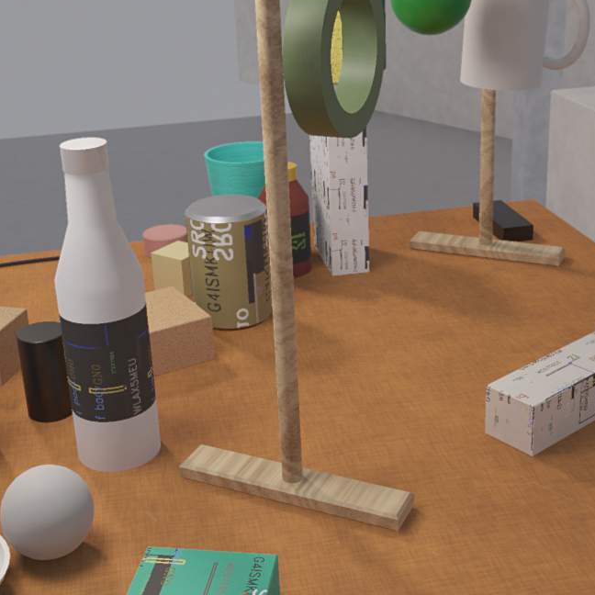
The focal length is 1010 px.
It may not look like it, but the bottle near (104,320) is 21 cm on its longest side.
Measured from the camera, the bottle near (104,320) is 60 cm away.
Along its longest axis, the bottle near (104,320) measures 21 cm.
